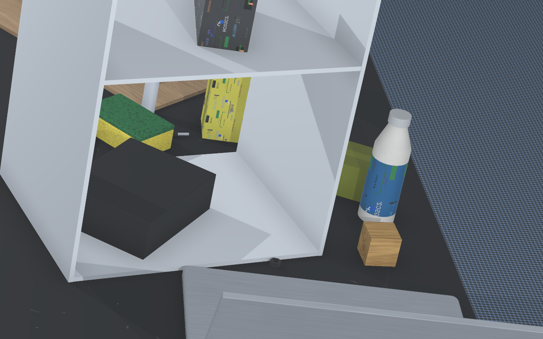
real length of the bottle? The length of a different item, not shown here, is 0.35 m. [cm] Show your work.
Depth ≈ 258.6 cm
Endpoints: (374, 221), (401, 109)
Span in pixels = √((401 - 374)² + (221 - 109)²) = 115 px
Focal length ≈ 1920 px
Actual span = depth · span in pixels / focal length = 258.6 · 115 / 1920 = 15.5 cm
